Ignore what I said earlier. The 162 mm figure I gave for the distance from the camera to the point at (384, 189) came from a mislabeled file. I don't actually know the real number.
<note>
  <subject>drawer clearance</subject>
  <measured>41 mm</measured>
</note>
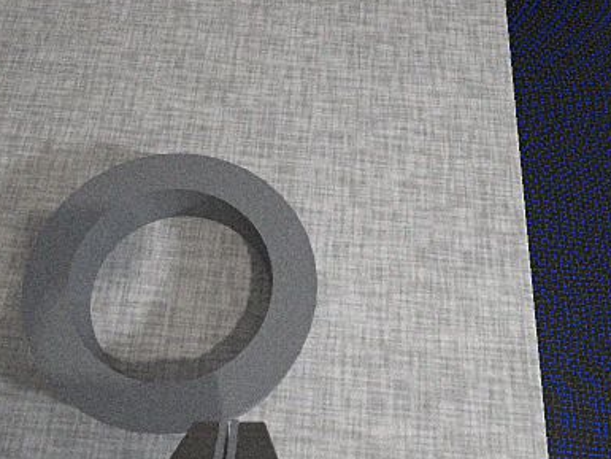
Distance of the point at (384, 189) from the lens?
214 mm

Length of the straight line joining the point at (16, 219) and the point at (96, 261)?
46 mm

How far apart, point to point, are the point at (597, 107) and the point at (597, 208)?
255 mm

